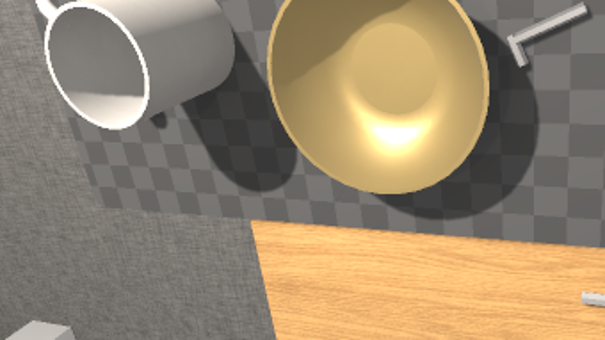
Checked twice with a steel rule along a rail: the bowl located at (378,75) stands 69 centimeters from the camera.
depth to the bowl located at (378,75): 69 centimeters.
